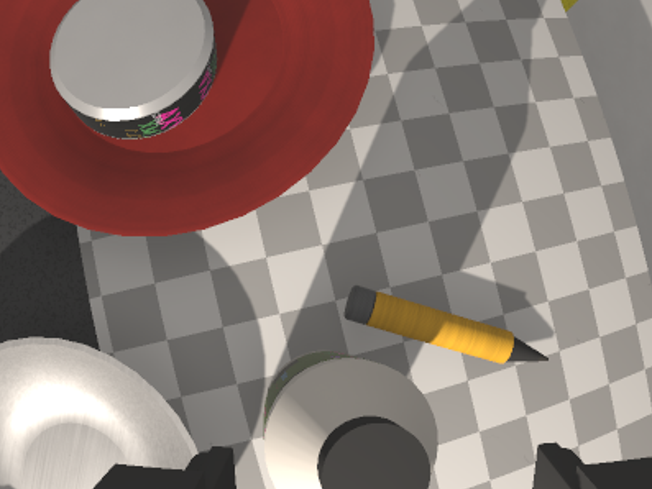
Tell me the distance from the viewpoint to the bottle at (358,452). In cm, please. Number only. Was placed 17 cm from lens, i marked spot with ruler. 17
